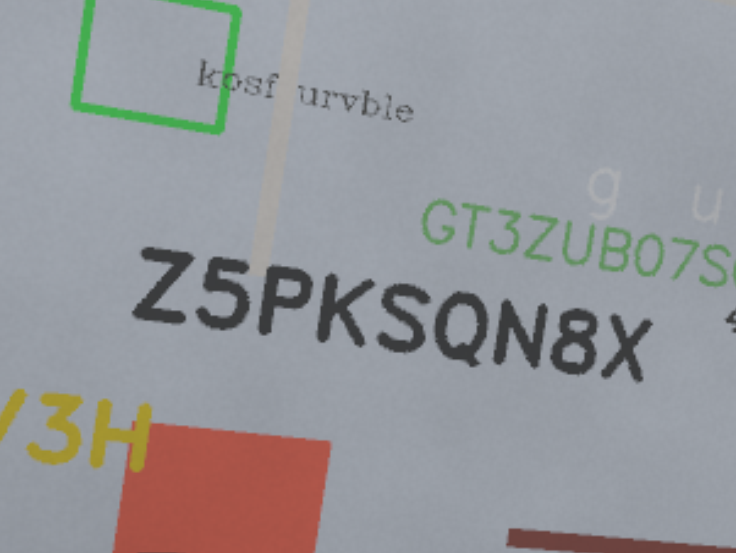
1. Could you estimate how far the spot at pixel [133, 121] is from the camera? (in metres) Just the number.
0.145
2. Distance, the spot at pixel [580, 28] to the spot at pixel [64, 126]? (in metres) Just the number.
0.071
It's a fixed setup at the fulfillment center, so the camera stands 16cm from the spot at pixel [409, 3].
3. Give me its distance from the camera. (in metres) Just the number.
0.16
